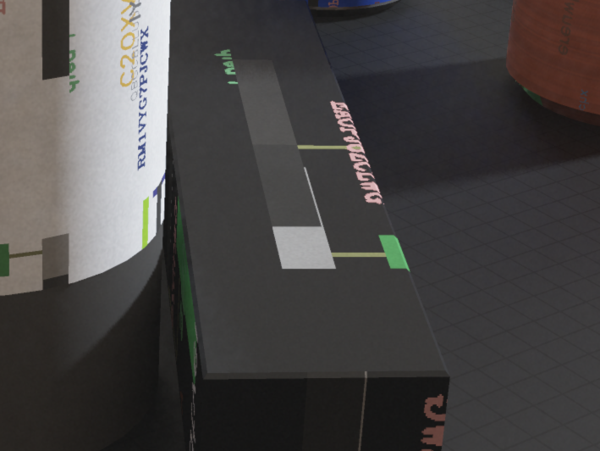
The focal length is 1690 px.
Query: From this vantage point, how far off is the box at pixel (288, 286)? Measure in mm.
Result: 324
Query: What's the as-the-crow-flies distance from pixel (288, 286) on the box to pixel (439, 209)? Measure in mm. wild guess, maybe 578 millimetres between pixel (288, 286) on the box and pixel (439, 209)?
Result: 128
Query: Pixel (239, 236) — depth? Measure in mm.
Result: 342
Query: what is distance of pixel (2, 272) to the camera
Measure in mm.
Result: 305
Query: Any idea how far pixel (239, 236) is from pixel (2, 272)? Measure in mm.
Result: 56
